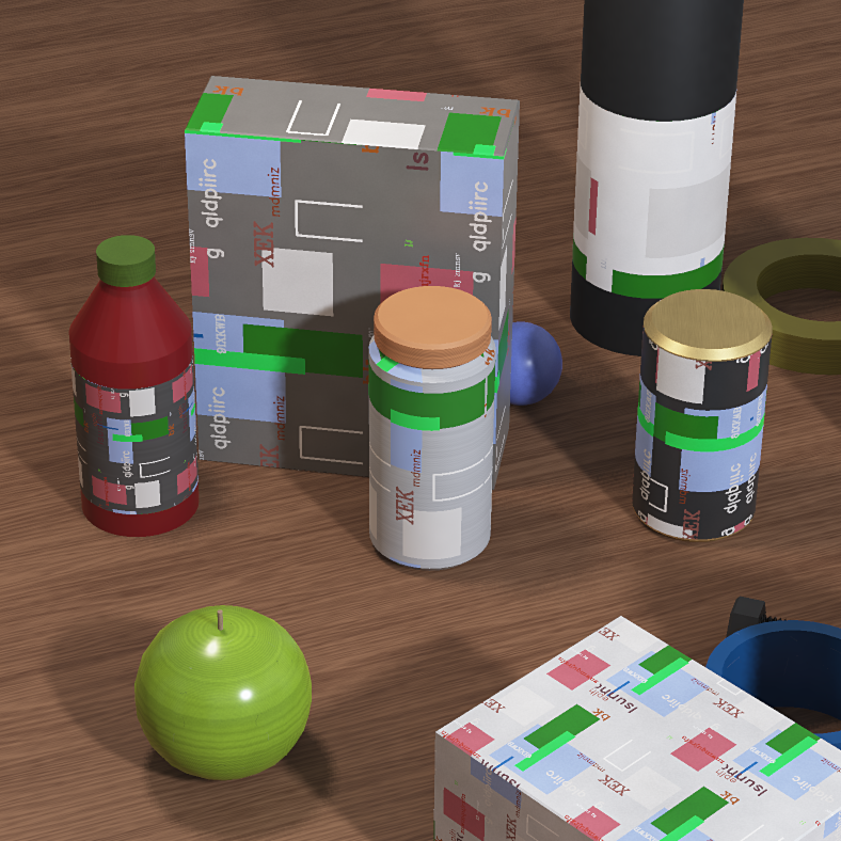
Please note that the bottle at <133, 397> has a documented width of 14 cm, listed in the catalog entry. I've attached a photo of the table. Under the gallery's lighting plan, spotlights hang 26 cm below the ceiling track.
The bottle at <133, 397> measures 14 cm across.
